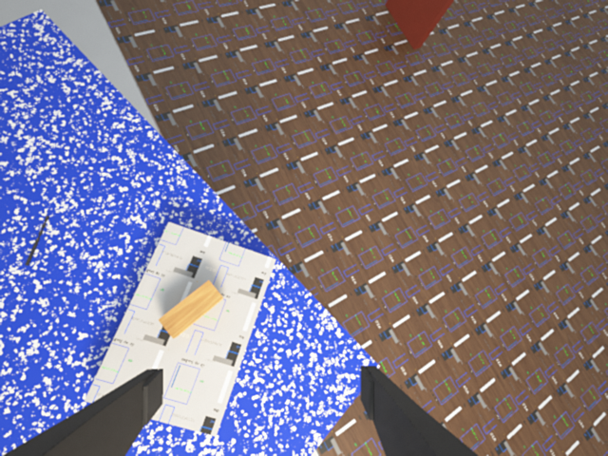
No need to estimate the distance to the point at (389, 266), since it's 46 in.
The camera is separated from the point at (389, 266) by 46 in.
